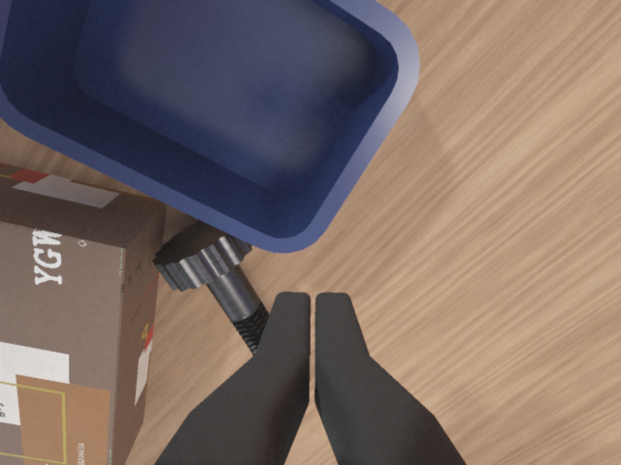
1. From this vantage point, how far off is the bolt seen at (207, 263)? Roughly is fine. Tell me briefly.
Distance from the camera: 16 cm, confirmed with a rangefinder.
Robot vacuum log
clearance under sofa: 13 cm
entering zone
That's 16 cm.
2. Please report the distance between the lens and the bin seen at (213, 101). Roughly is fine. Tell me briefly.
That's 17 cm.
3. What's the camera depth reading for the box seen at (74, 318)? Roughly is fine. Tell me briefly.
That's 16 cm.
